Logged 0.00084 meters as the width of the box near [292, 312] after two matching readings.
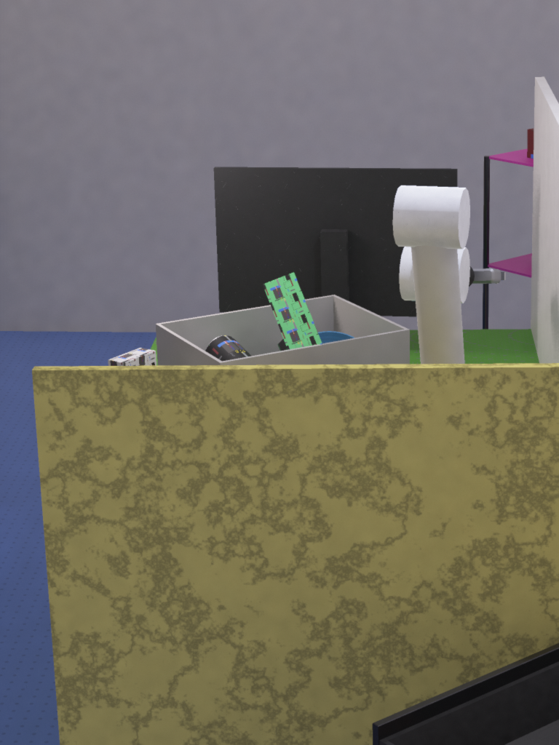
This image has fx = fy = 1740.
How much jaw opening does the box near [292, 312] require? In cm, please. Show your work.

0.00084 meters can't be right, so I'll go by the picture.
Depth ≈ 328.5 cm
Opposite edges: (276, 320), (307, 308)
Apparent size = √((307 - 276)² + (320 - 308)²) = 33 px
Actual size = depth · apparent size / focal length = 328.5 · 33 / 1740 = 6.2 cm
